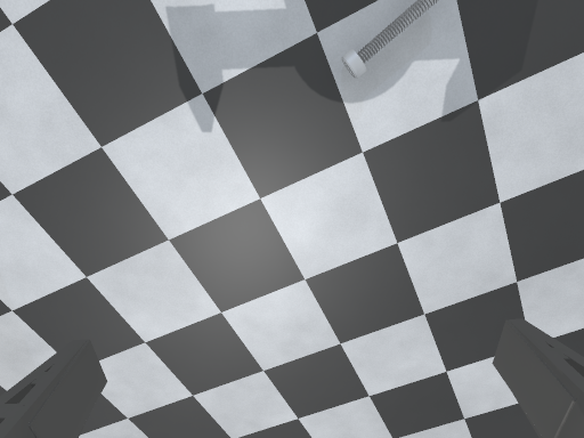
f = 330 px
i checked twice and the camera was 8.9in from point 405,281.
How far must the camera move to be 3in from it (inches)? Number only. 5.9
